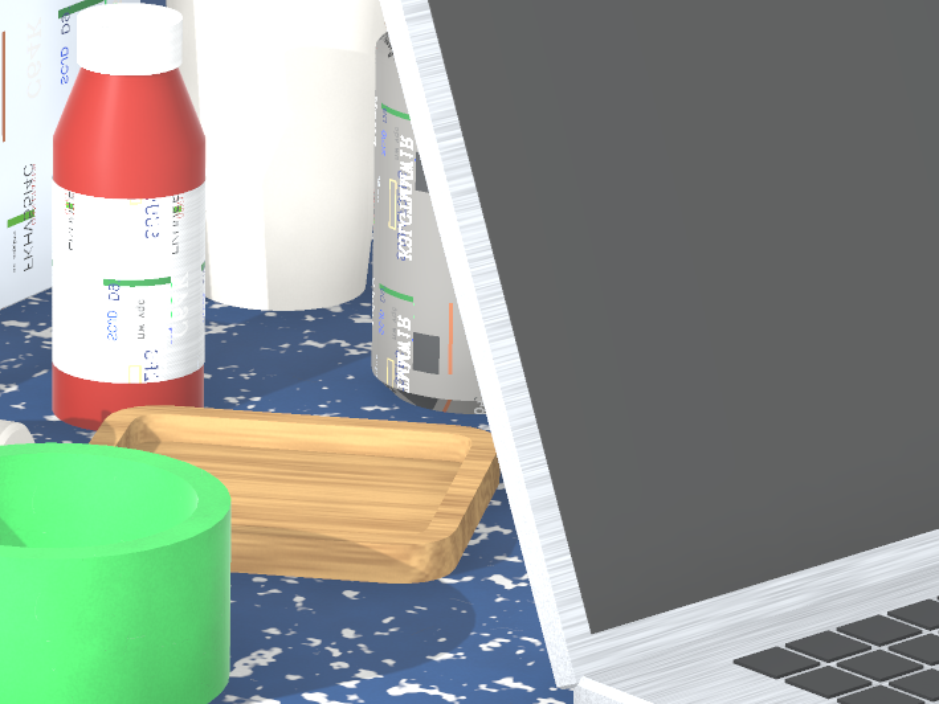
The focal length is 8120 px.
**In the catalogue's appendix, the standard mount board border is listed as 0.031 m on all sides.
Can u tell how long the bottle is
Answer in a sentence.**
It measures roughly 0.12 m.

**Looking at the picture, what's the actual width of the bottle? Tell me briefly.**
Just about 0.04 m.

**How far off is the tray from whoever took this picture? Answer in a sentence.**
The tray sits about 2.27 m away.

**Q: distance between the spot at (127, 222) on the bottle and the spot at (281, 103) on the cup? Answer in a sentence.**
My estimate is 0.12 m.

